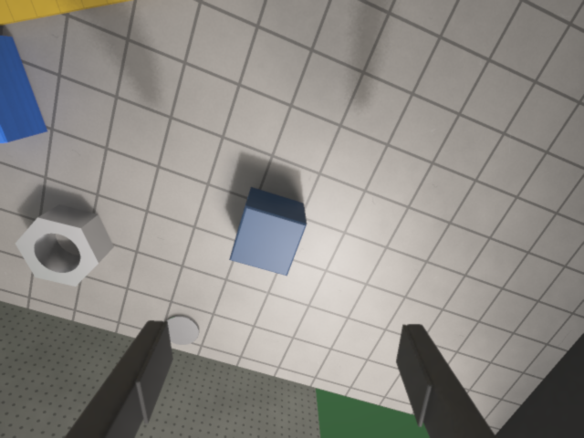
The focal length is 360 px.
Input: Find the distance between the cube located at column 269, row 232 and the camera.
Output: 15.4cm.
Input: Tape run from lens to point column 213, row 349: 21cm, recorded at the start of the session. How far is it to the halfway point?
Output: 10.5cm.
